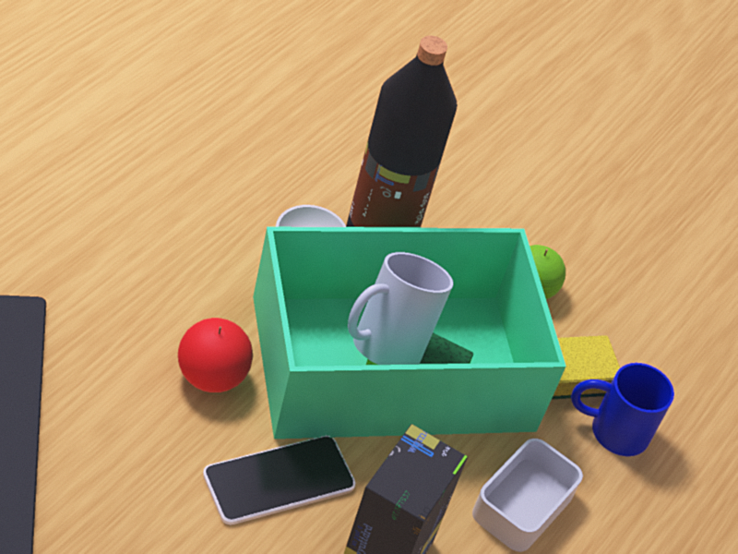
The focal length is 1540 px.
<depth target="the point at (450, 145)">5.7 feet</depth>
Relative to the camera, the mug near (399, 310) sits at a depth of 4.6 feet.
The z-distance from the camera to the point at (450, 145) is 5.7 feet.
